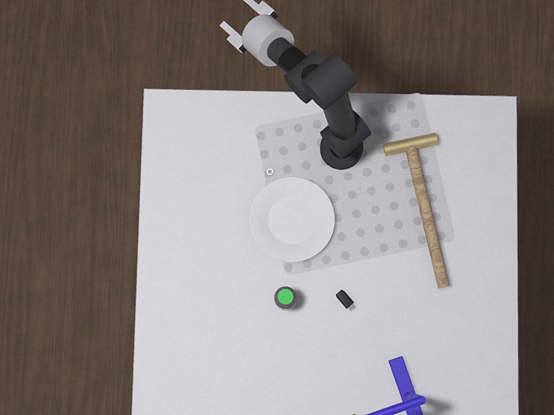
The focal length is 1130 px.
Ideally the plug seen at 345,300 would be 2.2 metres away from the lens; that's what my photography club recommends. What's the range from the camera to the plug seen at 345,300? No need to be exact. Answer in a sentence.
That's 2.3 metres.

